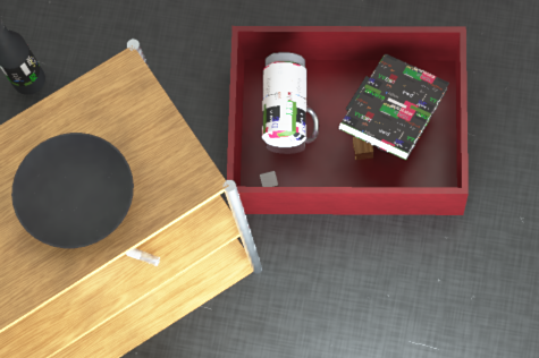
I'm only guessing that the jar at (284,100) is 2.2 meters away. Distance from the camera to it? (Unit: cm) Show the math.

Physical size ≈ 7.0 cm
Edge pixels: (263, 99), (305, 99)
Size in the image = 305 − 263 = 42 px
Focal length ≈ 1290 px
Depth = focal length × physical size ÷ size in the image = 1290 × 7.0 ÷ 42 = 215.0 cm
